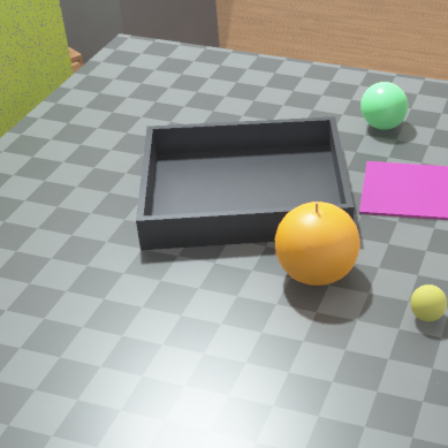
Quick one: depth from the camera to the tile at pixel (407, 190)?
39 in
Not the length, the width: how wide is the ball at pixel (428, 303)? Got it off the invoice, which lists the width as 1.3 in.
1.3 in
